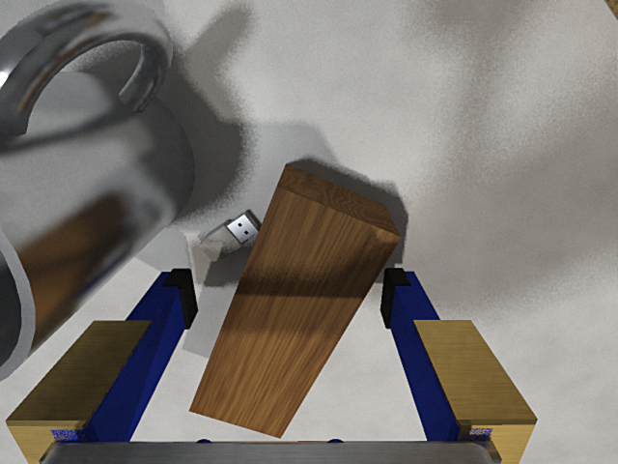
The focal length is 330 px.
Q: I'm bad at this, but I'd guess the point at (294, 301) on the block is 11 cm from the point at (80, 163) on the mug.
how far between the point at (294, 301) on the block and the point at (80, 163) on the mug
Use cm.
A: Approximately 9.6 cm.
